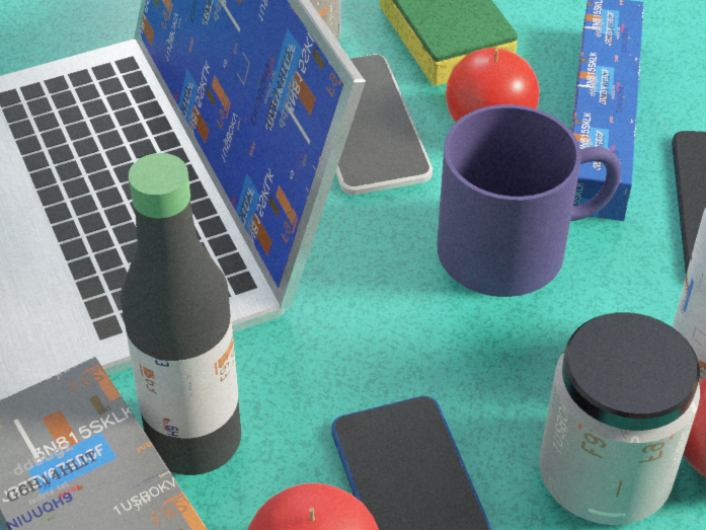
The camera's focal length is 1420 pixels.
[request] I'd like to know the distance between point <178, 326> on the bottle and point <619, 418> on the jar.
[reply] Approximately 0.244 metres.
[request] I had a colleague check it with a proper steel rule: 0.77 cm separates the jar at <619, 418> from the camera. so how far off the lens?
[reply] 0.77 cm can't be right. It looks like about 0.771 metres.
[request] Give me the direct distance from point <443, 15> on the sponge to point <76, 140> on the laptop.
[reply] Approximately 0.303 metres.
